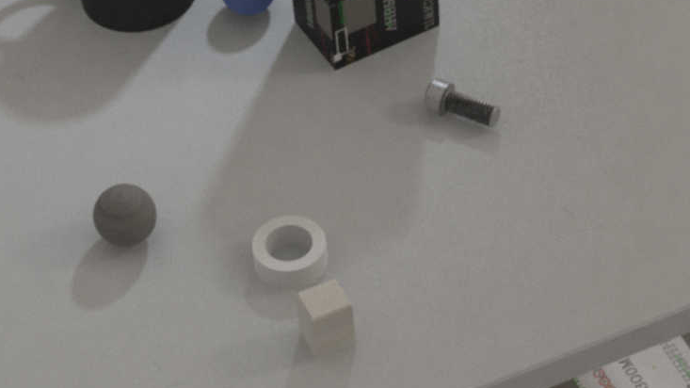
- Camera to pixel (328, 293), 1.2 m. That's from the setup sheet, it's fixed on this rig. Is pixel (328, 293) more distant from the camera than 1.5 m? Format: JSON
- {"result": false}
